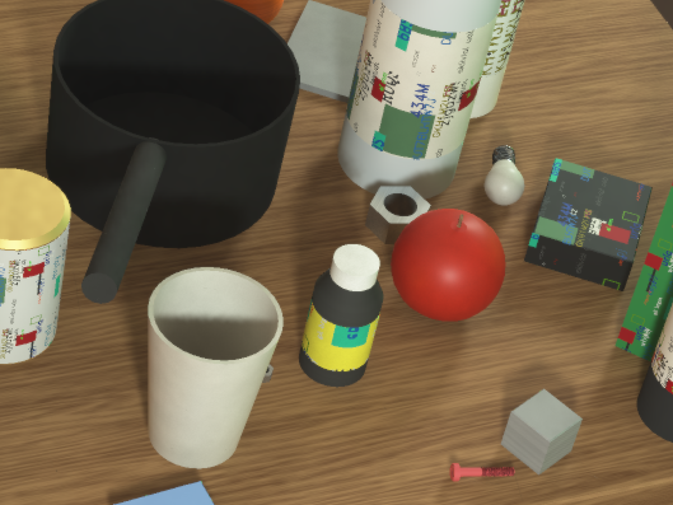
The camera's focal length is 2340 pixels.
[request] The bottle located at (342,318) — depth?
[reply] around 1.5 m
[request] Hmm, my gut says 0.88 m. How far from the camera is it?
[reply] around 1.5 m
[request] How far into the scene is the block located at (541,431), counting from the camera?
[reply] around 1.49 m
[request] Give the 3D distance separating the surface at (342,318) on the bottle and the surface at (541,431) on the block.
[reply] around 0.15 m
